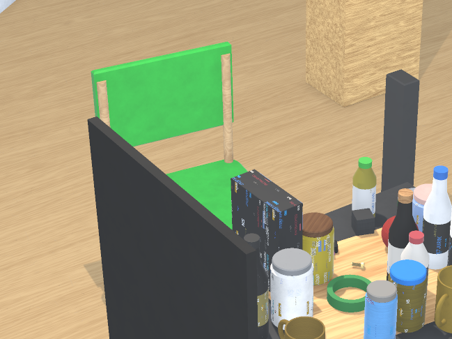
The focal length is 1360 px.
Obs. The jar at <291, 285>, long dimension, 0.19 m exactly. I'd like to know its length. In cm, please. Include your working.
Real size ≈ 19.0 cm (your figure)
There's nothing to calculate: the length is 19.0 cm.
